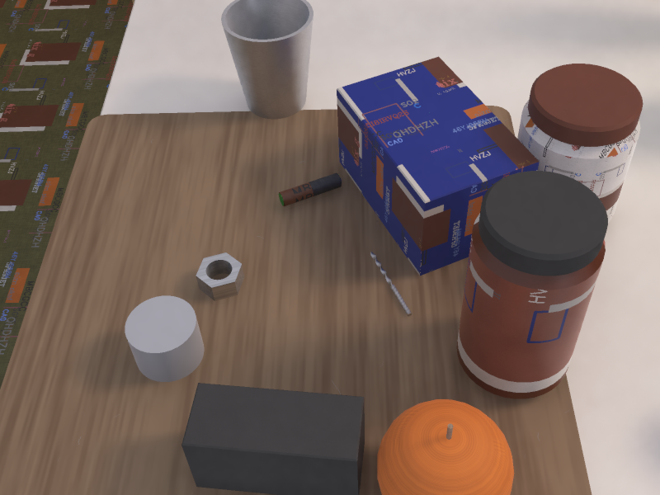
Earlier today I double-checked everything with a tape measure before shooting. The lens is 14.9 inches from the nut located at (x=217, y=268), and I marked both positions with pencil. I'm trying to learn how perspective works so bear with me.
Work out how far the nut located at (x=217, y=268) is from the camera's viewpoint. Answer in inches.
14.9
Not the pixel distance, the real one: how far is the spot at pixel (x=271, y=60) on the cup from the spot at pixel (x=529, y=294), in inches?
8.2
